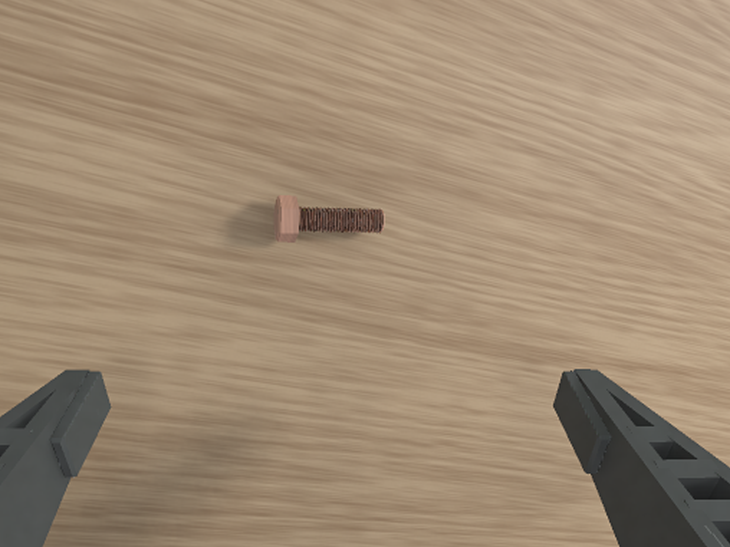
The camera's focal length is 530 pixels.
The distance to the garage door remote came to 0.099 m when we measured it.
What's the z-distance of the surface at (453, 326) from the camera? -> around 0.144 m
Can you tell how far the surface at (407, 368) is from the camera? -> around 0.142 m
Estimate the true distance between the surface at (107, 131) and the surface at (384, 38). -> around 0.066 m
